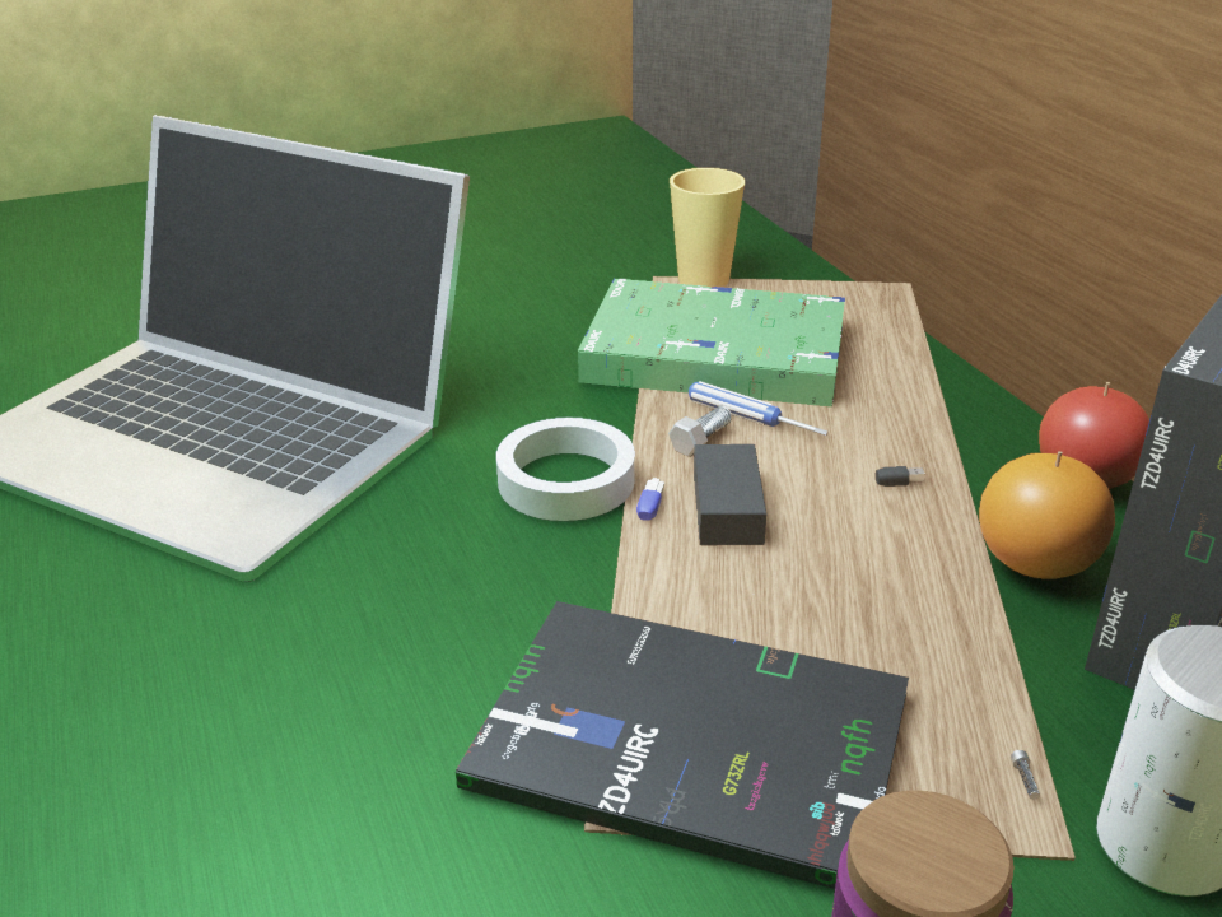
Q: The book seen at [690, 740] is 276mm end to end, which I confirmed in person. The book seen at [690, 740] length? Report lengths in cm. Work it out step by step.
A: Actual size ≈ 27.6 cm (given)
No estimate is needed, so the answer is 27.6 cm.
